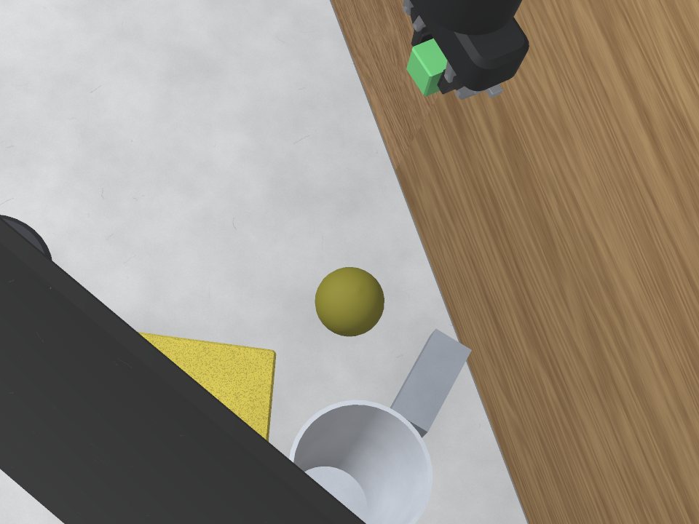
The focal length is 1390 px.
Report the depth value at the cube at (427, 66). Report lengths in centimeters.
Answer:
97.4 centimeters
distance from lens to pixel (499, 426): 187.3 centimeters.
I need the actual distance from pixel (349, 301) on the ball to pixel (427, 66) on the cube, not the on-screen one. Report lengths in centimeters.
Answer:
17.5 centimeters
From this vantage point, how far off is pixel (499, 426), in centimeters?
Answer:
187.3 centimeters
